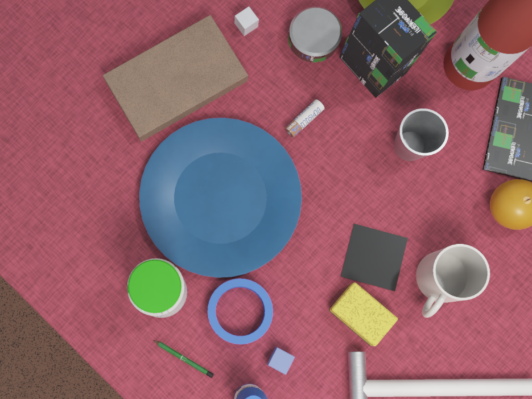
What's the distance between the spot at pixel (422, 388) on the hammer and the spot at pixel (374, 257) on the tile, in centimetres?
21
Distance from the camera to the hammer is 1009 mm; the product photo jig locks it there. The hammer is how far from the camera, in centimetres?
100.9
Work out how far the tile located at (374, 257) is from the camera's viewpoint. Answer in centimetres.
105.9
